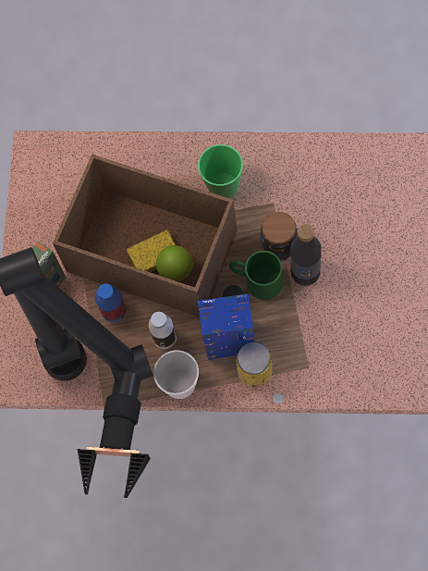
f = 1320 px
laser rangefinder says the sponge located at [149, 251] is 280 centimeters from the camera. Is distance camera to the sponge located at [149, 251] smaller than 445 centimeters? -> yes
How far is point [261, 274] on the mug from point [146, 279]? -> 27 centimeters
